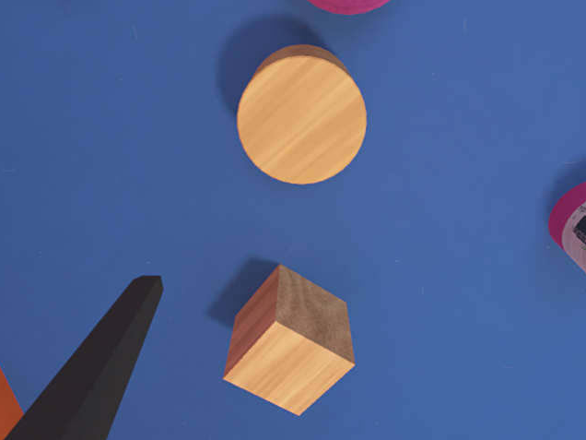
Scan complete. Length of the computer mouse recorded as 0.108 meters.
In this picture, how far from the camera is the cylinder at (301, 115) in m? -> 0.175
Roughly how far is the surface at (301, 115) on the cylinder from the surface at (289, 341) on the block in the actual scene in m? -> 0.117
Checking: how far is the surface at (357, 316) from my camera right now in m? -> 0.281
